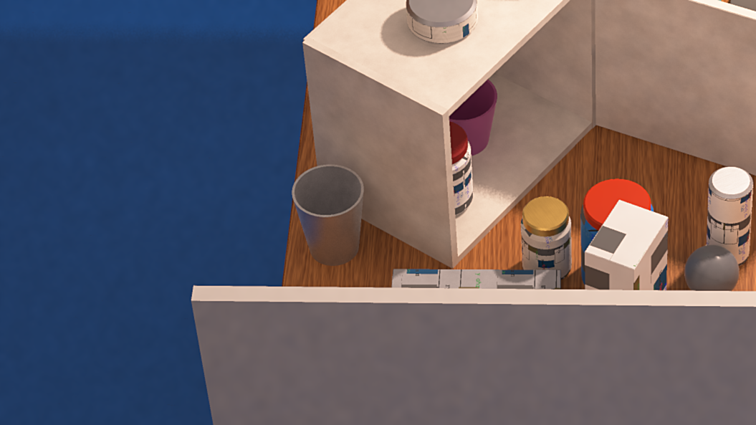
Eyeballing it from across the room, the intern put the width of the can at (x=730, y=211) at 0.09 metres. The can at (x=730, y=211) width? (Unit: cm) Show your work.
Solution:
Depth ~ 331.2 cm
Edges: (707, 215), (750, 217)
Size in pixels = sqrt((750 - 707)**2 + (217 - 215)**2) = 43 px
Focal length ~ 2750 px
Actual size = depth * size in pixels / focal length = 331.2 * 43 / 2750 = 5.2 cm
